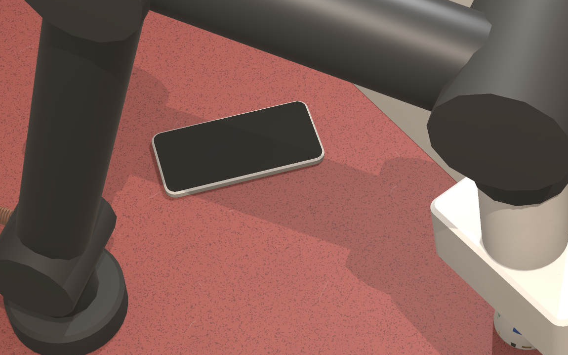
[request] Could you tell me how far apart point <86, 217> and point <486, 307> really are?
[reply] 37.1cm
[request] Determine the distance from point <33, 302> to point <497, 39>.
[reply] 51.3cm
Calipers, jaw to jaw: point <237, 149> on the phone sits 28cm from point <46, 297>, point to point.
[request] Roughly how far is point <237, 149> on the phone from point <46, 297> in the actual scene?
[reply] 28cm
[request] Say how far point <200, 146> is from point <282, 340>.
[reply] 22.5cm
